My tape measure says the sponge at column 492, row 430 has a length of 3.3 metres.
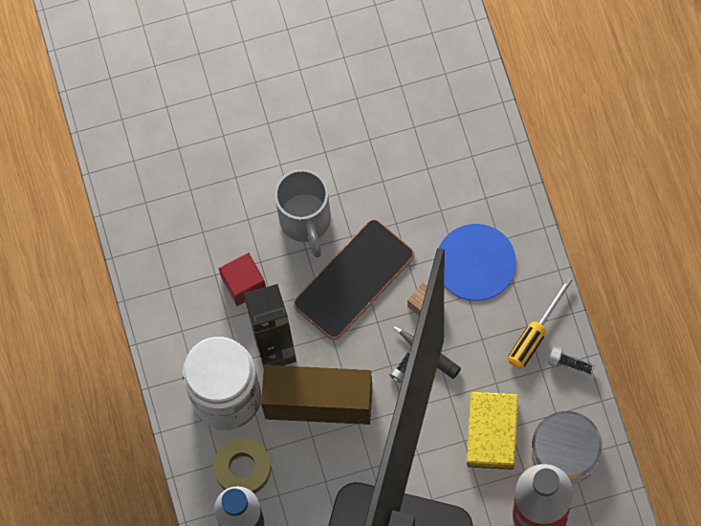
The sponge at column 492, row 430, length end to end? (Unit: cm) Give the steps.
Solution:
3.3 metres can't be right, so I'll go by the picture.
Distance ~ 291.9 cm
Edges: (490, 468), (494, 393)
Apparent span = sqrt((494 - 490)**2 + (468 - 393)**2) = 75 px
Focal length ~ 2410 px
Physical span = distance * apparent span / focal length = 291.9 * 75 / 2410 = 9.1 cm
